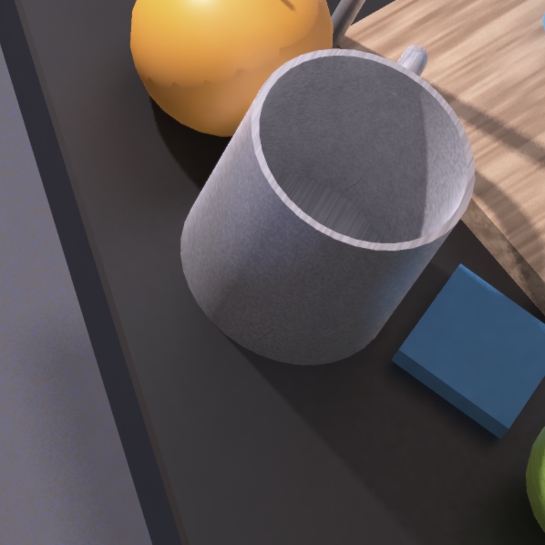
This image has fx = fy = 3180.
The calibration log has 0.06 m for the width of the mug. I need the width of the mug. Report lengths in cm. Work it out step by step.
True span: about 6.0 cm (given)
So the width is 6.0 cm.
